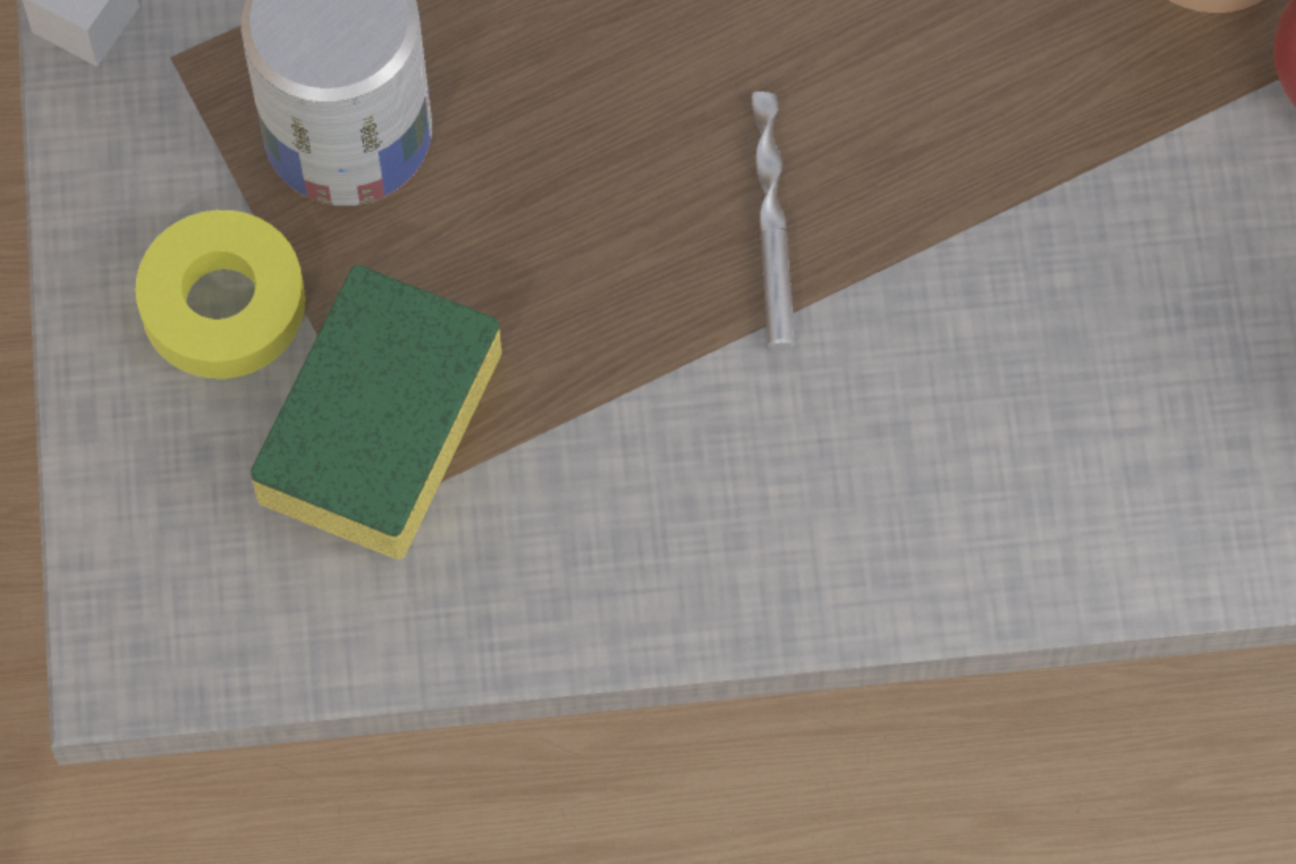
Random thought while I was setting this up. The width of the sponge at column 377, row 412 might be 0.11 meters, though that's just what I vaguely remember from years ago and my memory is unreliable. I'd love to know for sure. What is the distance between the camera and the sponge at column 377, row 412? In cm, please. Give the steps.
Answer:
Real size ~ 7.4 cm
Endpoints: (298, 373), (456, 448)
Size in pixels = sqrt((456 - 298)**2 + (448 - 373)**2) = 175 px
Focal length ~ 4220 px
Depth = focal length * real size / size in pixels = 4220 * 7.4 / 175 = 178.4 cm
